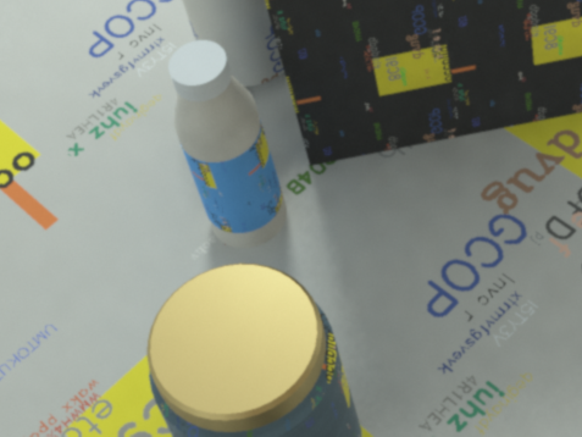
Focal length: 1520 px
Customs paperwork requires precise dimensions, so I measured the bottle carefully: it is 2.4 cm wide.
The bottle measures 2.4 cm across.
